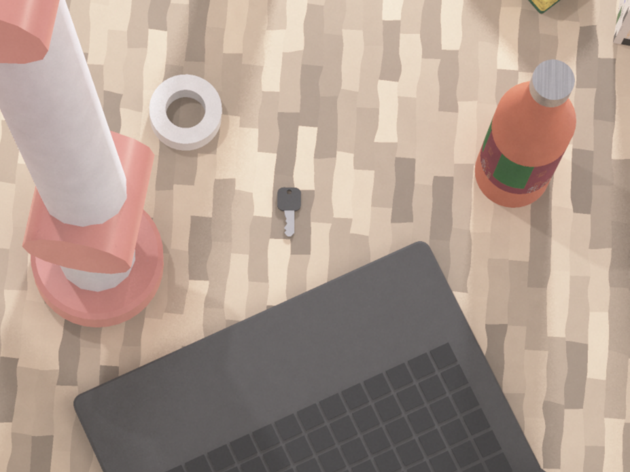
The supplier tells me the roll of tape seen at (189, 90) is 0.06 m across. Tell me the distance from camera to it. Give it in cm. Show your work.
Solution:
Physical size = 6.0 cm, as given
Endpoints: (149, 112), (221, 112)
Apparent size = 221 − 149 = 72 px
Focal length ≈ 2470 px
Distance = focal length × physical size / apparent size = 2470 × 6.0 / 72 = 205.8 cm
